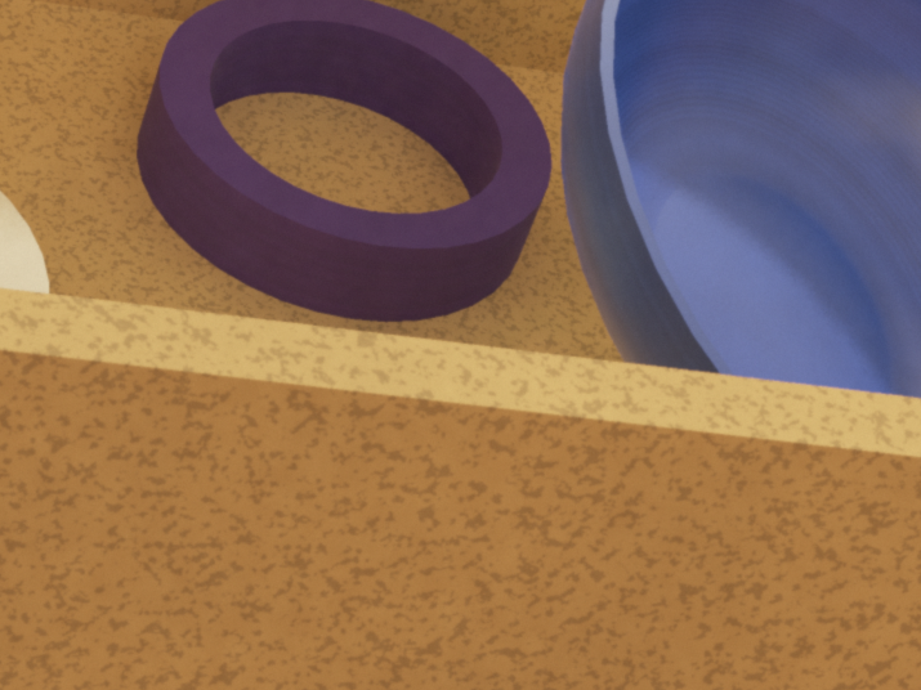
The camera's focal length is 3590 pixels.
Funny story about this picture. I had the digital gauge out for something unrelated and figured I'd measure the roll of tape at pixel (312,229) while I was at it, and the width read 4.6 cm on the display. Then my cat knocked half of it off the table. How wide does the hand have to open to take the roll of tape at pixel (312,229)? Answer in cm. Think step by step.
Real span ≈ 4.6 cm (as stated)
So the width is 4.6 cm.
